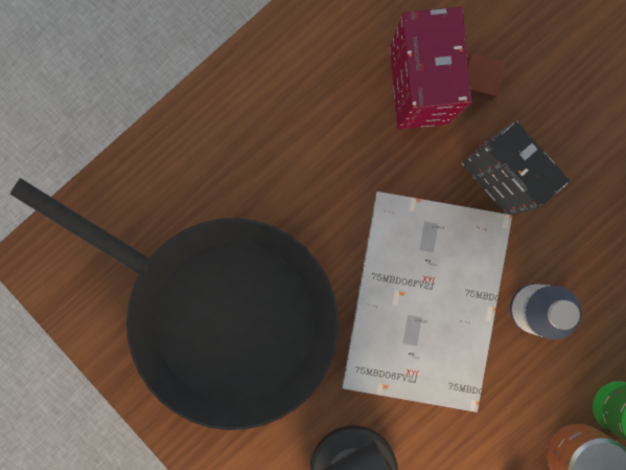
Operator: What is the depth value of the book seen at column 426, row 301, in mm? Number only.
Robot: 1224
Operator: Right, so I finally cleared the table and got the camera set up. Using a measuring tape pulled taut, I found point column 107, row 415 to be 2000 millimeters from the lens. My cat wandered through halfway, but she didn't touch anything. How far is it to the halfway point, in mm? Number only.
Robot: 1000
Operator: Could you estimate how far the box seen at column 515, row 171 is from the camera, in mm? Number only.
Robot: 1132
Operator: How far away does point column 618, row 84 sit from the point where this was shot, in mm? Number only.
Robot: 1320
